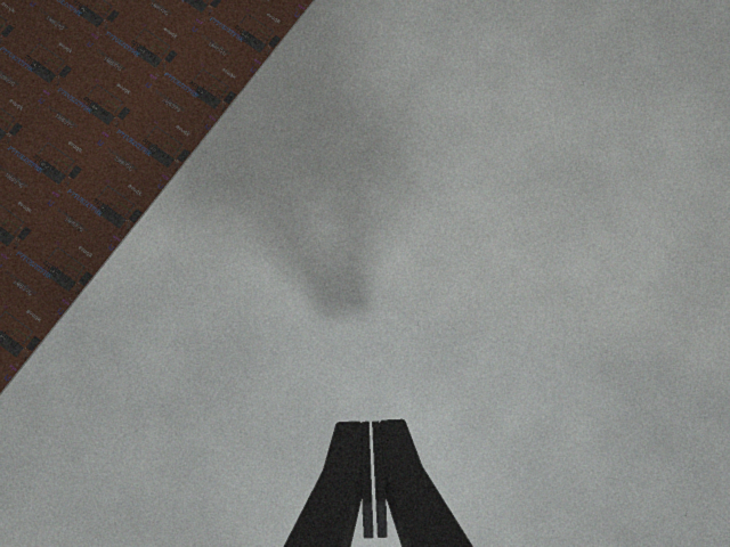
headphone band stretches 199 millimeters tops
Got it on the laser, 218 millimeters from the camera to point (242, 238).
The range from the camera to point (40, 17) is 1251 millimeters.
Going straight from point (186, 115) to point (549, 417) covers 1358 millimeters.
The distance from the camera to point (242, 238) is 218 millimeters.
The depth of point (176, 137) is 1218 millimeters.
